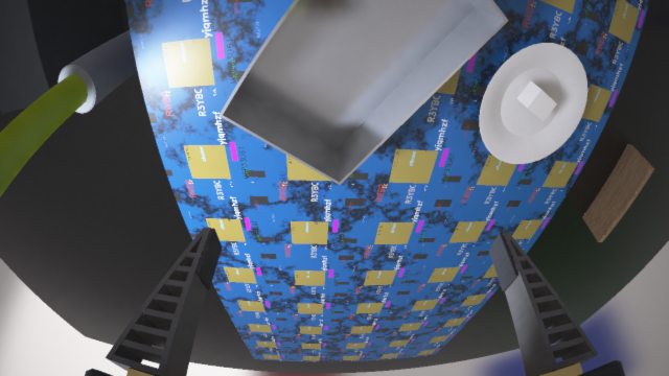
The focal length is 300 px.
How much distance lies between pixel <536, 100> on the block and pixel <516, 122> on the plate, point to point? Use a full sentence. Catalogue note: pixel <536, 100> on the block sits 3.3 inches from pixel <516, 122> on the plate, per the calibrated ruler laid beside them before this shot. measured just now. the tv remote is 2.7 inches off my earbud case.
The direct distance between pixel <536, 100> on the block and pixel <516, 122> on the plate works out to 3.3 inches.
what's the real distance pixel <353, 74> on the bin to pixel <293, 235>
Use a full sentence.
The Euclidean distance from pixel <353, 74> on the bin to pixel <293, 235> measures 17.2 inches.
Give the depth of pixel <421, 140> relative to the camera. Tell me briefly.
The camera is separated from pixel <421, 140> by 23 inches.
